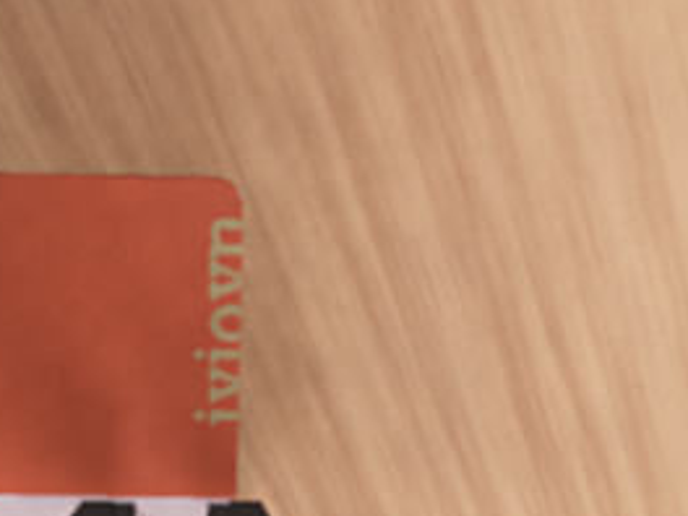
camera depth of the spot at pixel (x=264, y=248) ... 12.6 centimetres
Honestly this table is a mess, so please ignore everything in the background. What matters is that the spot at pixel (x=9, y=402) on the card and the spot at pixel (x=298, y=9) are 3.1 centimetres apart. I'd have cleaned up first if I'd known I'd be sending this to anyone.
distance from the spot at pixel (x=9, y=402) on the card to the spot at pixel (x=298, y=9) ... 3.1 centimetres
